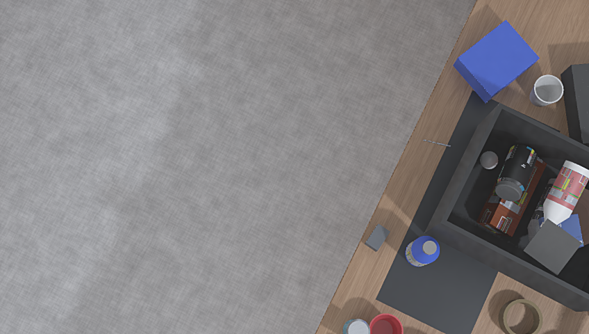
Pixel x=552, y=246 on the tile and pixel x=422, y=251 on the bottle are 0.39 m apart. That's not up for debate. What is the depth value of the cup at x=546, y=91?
approx. 2.84 m

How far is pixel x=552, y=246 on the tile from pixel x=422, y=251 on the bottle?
0.39 m

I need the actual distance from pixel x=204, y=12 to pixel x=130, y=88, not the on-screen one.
approx. 0.51 m

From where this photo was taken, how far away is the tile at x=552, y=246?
approx. 2.53 m

